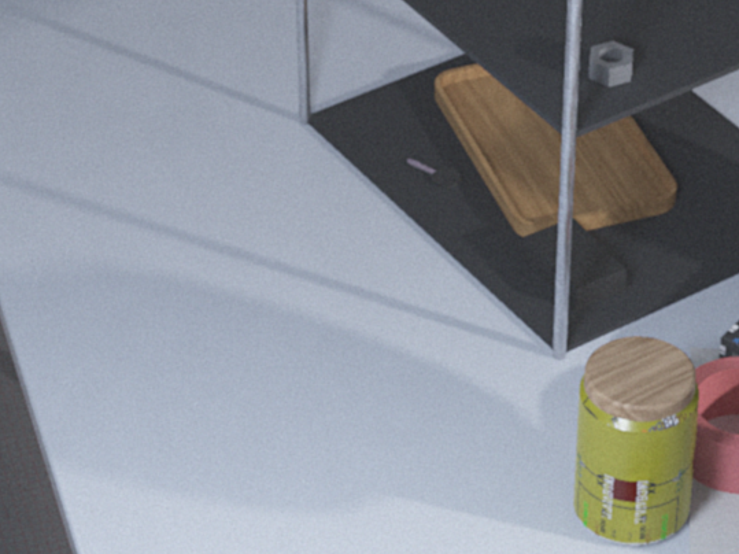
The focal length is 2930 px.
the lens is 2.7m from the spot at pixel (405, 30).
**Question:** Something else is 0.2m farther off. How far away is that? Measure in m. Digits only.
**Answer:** 2.9

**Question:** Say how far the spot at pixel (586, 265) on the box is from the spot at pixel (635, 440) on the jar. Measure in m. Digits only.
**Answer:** 0.31

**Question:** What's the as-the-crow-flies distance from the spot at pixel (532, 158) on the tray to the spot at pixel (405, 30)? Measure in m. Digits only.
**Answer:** 0.23

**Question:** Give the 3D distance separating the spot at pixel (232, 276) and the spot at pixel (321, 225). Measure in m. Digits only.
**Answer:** 0.1

